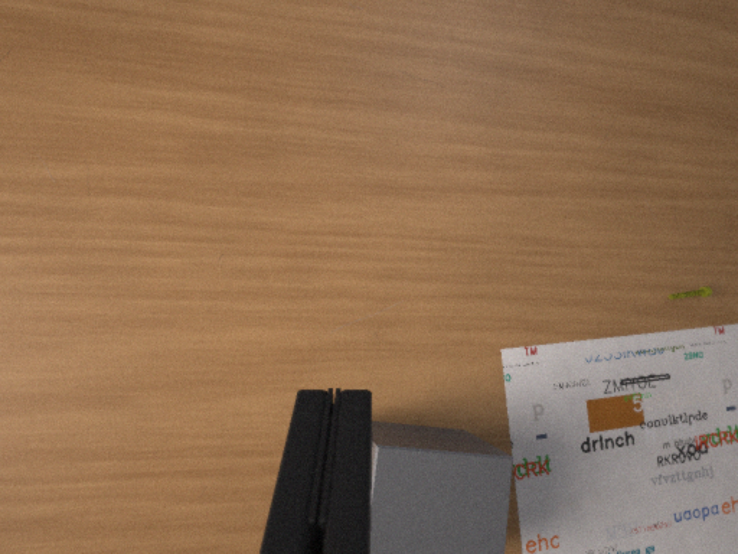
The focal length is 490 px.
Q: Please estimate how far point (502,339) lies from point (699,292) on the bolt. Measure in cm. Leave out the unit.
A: 11.8
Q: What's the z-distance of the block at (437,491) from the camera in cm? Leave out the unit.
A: 18
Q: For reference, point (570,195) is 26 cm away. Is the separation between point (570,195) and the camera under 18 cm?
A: nope
